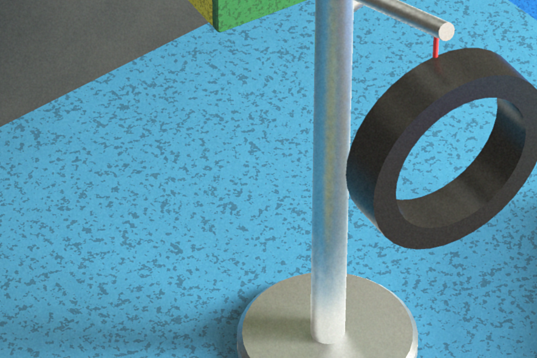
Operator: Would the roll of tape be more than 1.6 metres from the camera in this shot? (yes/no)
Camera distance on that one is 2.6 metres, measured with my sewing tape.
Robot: yes
